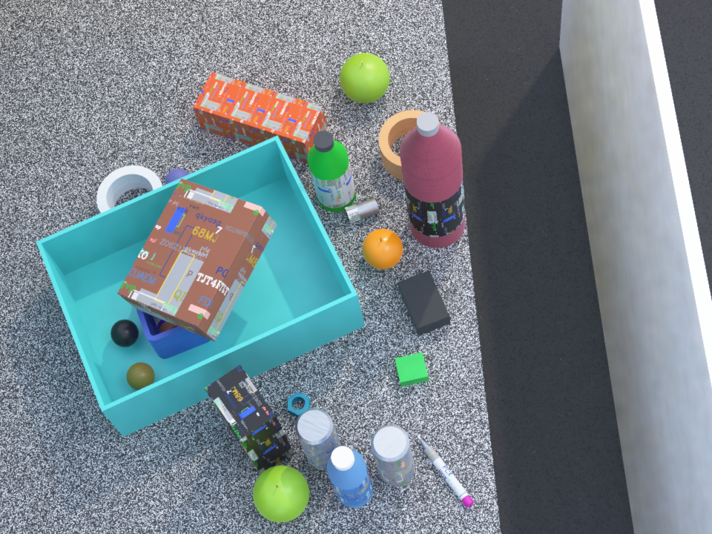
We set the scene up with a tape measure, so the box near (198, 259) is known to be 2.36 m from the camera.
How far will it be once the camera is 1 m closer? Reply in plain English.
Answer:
That comes to 1.36 m.
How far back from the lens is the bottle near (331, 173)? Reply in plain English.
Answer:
Depth: 2.47 m.
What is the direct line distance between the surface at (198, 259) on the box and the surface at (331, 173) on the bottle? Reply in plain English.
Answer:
It comes to 0.3 m.
